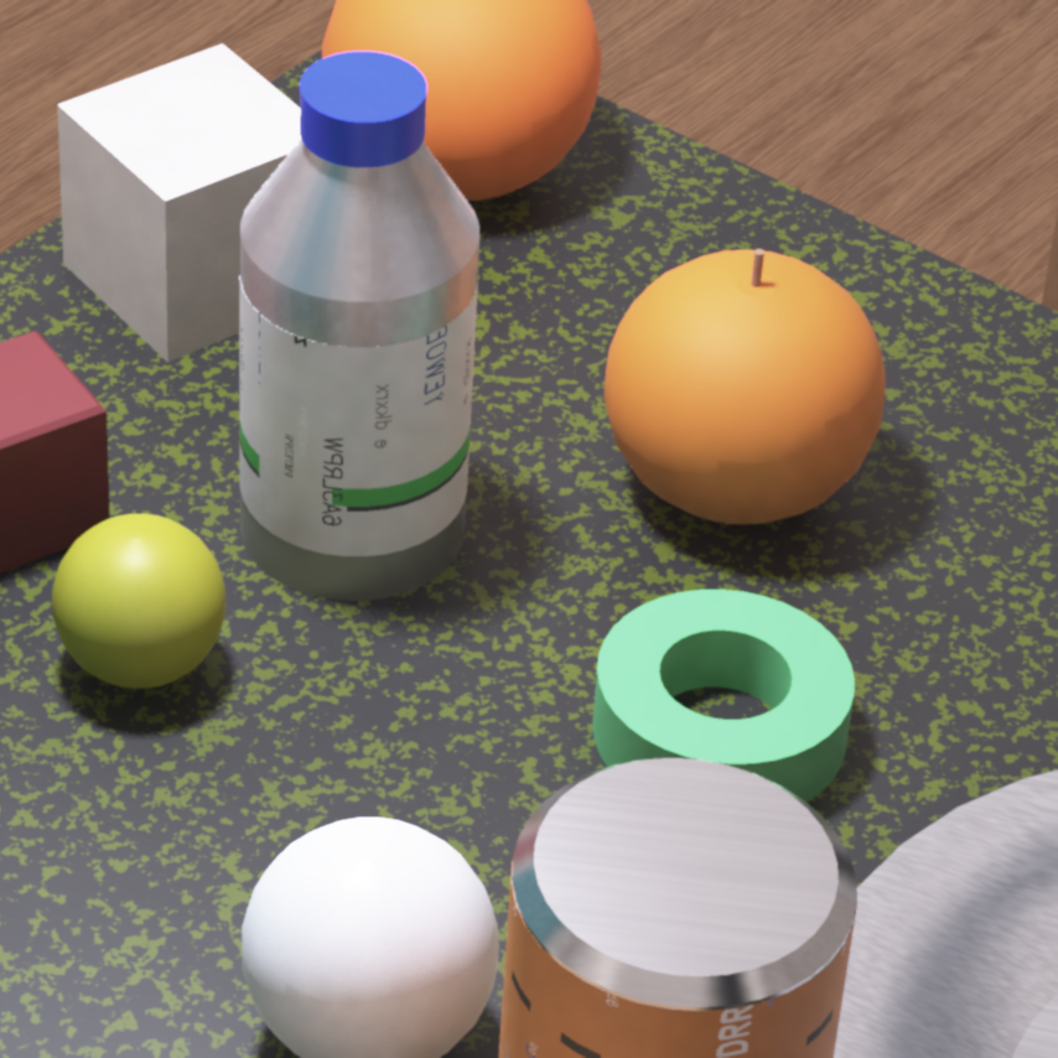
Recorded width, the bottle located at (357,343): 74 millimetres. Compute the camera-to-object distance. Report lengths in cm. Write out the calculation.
Actual size ≈ 7.4 cm (your figure)
Edges: (240, 325), (475, 325)
Size in the image = 475 − 240 = 235 px
Focal length ≈ 3760 px
Distance = focal length × actual size / size in the image = 3760 × 7.4 / 235 = 118.4 cm
